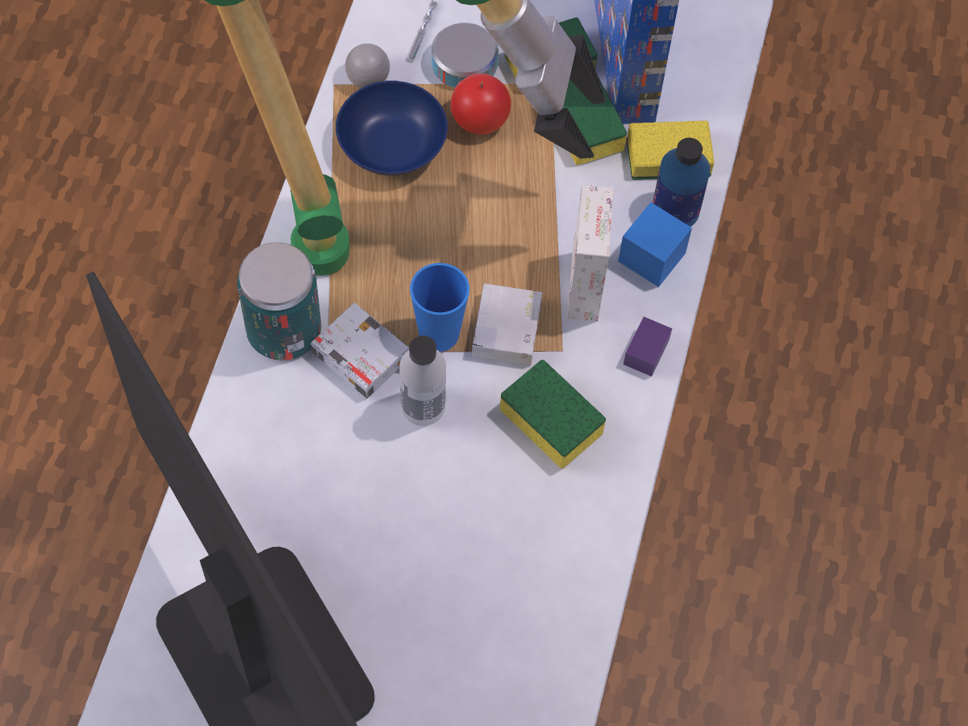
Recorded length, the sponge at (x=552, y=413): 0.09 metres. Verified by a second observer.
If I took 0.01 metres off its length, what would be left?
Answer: 0.08 metres
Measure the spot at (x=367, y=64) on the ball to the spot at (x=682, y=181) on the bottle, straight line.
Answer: 0.35 metres
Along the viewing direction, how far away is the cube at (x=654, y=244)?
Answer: 1.75 metres
